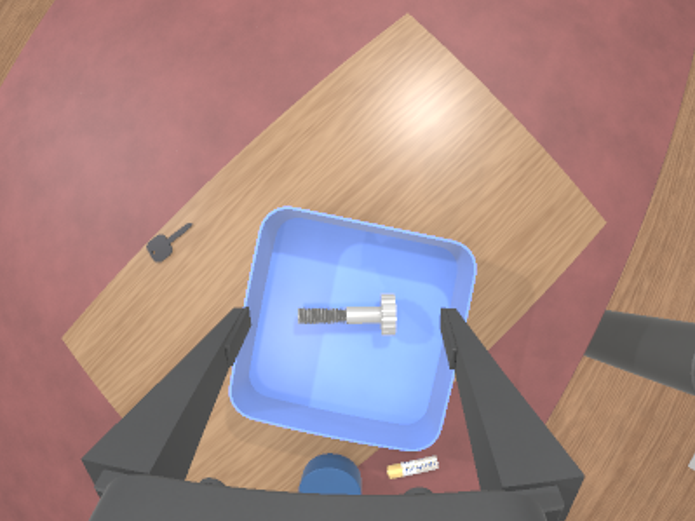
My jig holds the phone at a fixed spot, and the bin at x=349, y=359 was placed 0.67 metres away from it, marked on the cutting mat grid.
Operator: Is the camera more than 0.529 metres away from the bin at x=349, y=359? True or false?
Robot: True.
